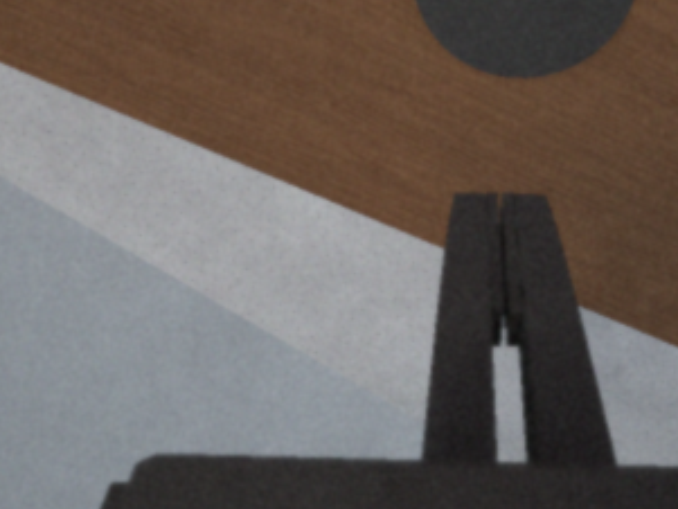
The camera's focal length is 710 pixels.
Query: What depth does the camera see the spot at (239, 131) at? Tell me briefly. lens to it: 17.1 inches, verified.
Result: The spot at (239, 131) has a depth from the camera of 17.1 inches.
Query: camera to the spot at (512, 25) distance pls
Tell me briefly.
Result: The distance from the camera to the spot at (512, 25) is 14 inches.
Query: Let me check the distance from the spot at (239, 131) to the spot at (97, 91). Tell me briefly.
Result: The straight-line distance between the spot at (239, 131) and the spot at (97, 91) is 3.3 inches.
